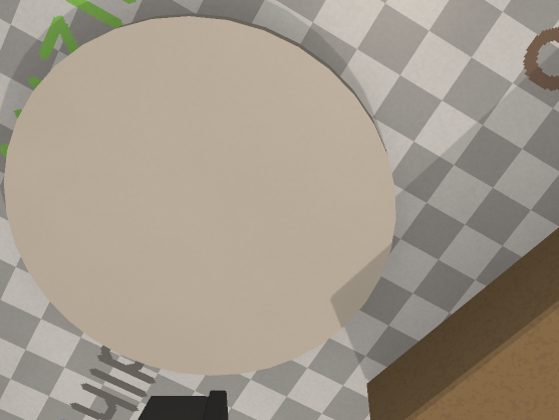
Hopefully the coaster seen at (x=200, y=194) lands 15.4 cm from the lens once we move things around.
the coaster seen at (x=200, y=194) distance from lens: 14.4 cm
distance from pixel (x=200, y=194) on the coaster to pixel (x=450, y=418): 7.2 cm
